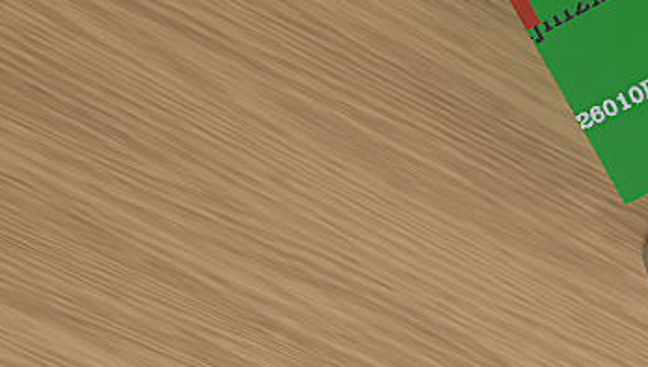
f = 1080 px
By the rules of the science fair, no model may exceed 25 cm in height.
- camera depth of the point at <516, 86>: 27.9 cm
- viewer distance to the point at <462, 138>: 28.7 cm
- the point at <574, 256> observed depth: 30 cm
